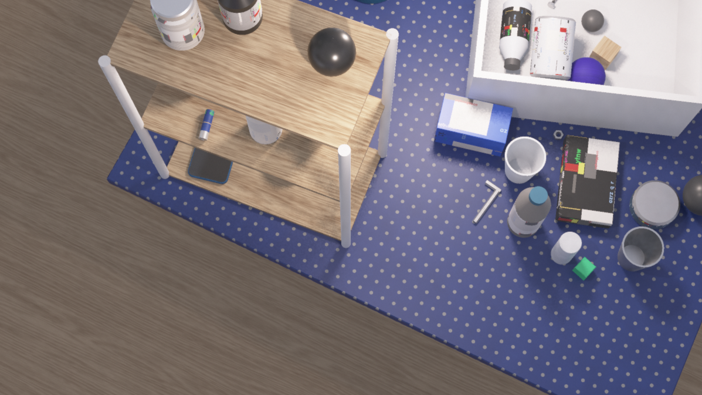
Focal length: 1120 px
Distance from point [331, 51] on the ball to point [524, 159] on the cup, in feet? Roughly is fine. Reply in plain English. The direct distance between point [524, 159] on the cup and point [331, 51] on the ball works out to 2 feet.
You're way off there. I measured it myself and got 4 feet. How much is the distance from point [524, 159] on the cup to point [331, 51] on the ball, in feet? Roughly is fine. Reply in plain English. From point [524, 159] on the cup to point [331, 51] on the ball it is 4 feet.
